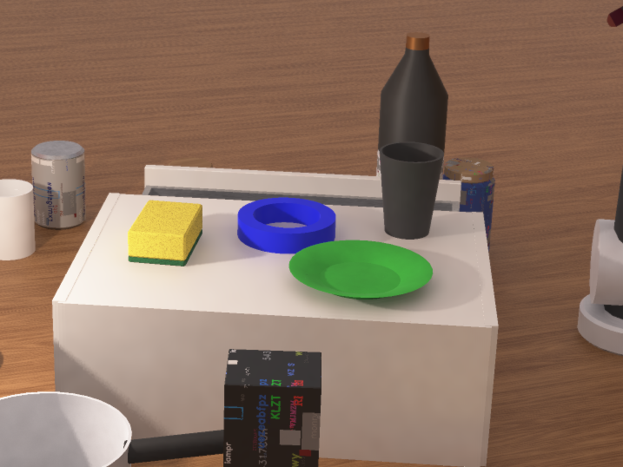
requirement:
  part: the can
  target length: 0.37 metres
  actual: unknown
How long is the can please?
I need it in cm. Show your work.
Depth ≈ 208.2 cm
Endpoints: (57, 140), (59, 229)
Apparent size = √((59 − 57)² + (229 − 140)²) = 89 px
Focal length ≈ 1480 px
Physical size = depth × apparent size / focal length = 208.2 × 89 / 1480 = 12.5 cm
